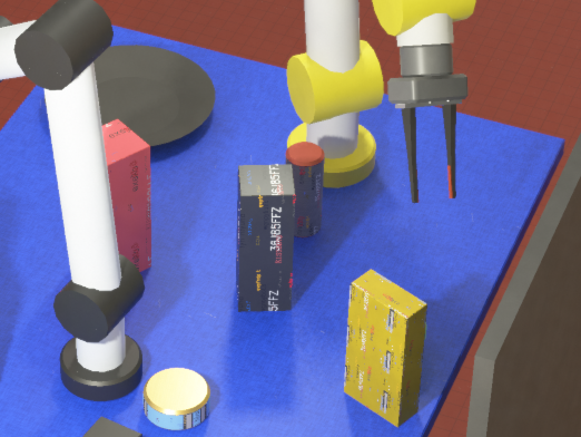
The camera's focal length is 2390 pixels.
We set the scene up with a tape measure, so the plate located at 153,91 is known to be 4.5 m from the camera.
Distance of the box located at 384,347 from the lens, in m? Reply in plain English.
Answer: 3.8 m.
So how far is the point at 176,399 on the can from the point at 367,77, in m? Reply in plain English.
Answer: 0.7 m
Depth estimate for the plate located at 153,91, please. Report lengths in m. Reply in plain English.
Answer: 4.5 m.
